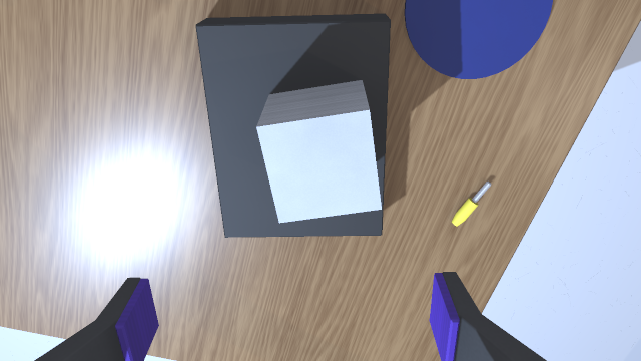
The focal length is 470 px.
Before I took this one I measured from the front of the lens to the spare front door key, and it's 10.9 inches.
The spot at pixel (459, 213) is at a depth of 13.7 inches.
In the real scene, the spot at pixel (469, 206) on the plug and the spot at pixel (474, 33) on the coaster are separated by 4.8 inches, point to point.
